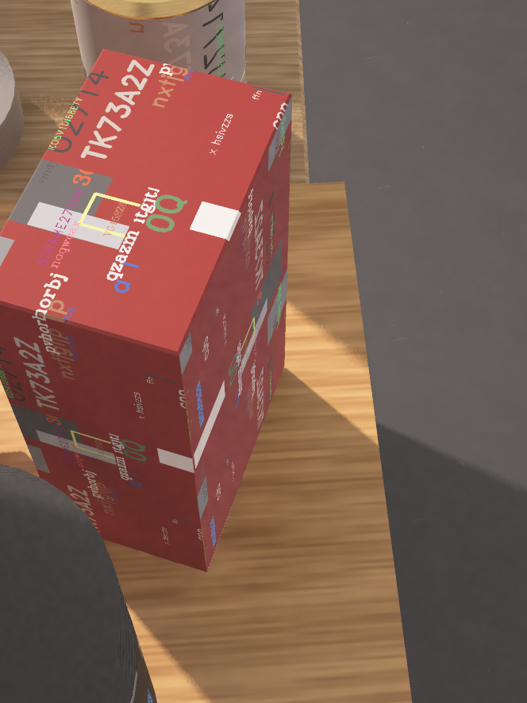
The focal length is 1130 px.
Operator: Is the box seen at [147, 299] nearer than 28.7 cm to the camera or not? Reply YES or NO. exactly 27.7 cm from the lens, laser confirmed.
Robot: YES.
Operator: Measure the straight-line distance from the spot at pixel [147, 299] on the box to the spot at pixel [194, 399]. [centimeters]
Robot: Approx. 3.5 cm.
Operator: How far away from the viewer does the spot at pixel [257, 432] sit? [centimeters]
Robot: Approx. 41.9 cm.
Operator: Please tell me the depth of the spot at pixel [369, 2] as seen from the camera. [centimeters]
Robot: Approx. 166 cm.
